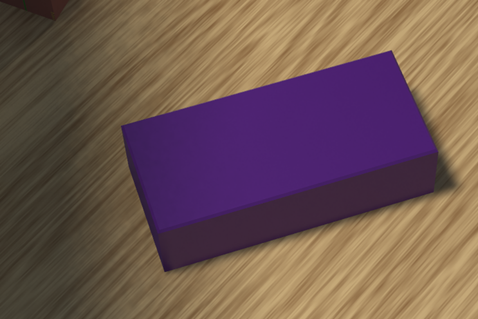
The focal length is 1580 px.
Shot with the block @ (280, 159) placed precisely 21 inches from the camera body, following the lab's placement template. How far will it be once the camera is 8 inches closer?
13 inches
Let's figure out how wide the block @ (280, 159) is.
Approximately 2 inches
